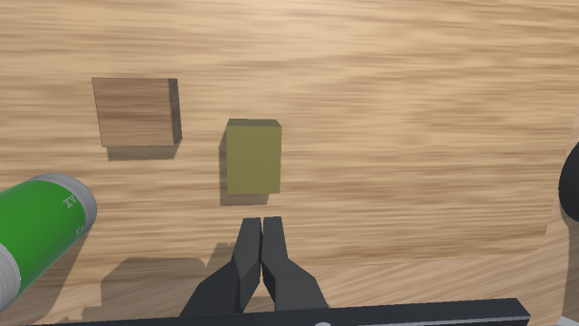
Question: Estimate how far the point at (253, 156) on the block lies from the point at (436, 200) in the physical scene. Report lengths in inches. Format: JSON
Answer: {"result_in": 5.9}

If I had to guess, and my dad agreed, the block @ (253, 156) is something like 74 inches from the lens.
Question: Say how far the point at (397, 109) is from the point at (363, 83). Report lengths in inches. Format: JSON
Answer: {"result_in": 1.2}

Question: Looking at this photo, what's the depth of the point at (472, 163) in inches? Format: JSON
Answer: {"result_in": 9}

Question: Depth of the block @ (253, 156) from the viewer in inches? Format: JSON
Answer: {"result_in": 6.7}

